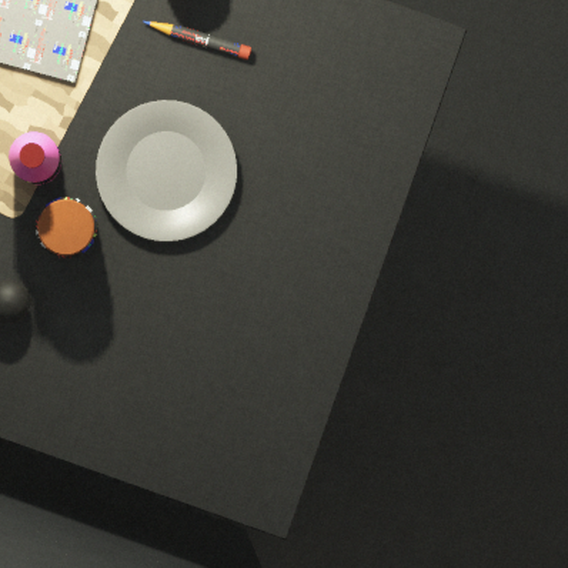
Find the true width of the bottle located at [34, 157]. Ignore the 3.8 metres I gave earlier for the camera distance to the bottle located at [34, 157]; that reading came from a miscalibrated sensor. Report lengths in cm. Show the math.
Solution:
Depth: about 274.2 cm
Edges: (9, 157), (60, 157)
Size in the image = 60 - 9 = 51 px
Focal length: about 2260 px
Physical size = depth * size in the image / focal length = 274.2 * 51 / 2260 = 6.2 cm
